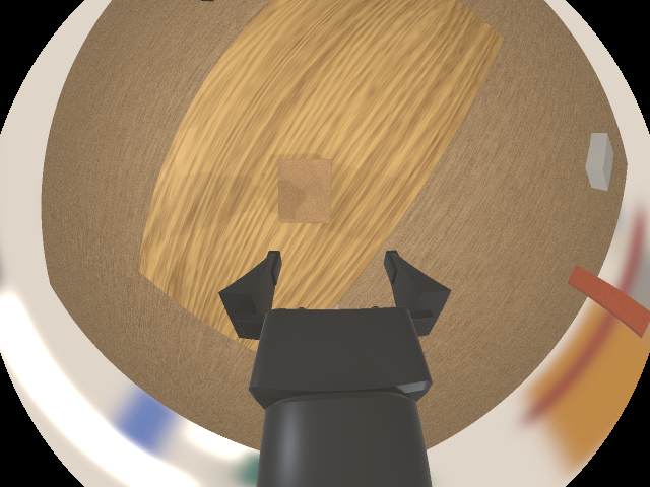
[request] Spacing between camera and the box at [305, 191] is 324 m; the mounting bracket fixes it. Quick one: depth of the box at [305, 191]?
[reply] That 324 m doesn't fit this picture. I'd estimate 324 mm.
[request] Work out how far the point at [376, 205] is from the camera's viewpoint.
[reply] It's about 392 mm away.
